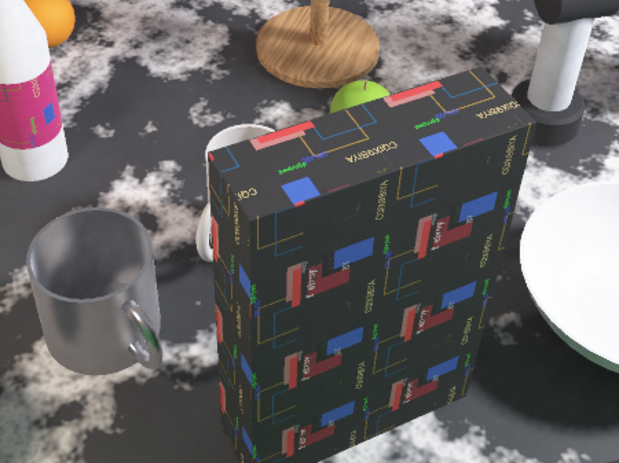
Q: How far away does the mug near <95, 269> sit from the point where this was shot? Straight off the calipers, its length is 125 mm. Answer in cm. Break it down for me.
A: Physical size ≈ 12.5 cm (your figure)
Edge pixels: (84, 209), (103, 375)
Size in the image = √((103 − 84)² + (375 − 209)²) = 167 px
Focal length ≈ 980 px
Distance from the camera = focal length × physical size ÷ size in the image = 980 × 12.5 ÷ 167 = 73.4 cm
